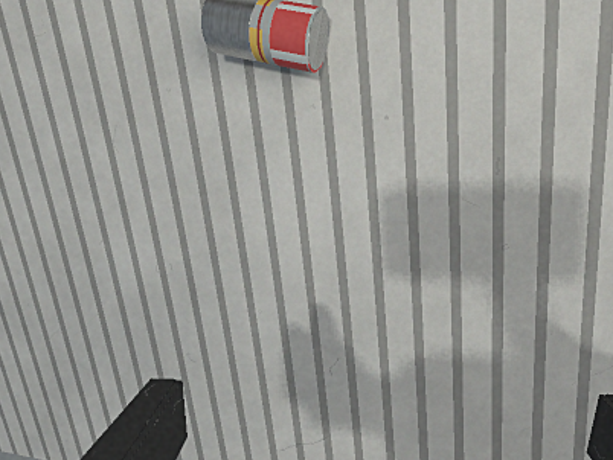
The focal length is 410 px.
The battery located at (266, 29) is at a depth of 0.174 m.
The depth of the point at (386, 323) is 0.216 m.
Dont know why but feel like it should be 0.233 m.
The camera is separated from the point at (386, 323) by 0.216 m.
